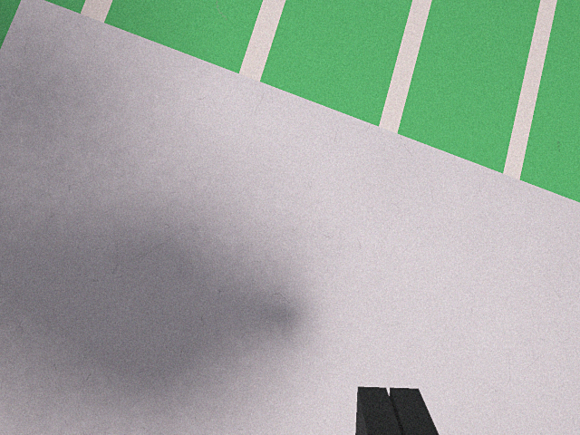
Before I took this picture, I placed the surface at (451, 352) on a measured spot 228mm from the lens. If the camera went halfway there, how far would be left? Going by the figure you gave, it's 114mm.
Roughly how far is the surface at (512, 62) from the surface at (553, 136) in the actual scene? I get 47mm.
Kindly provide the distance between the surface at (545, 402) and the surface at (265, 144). I get 193mm.
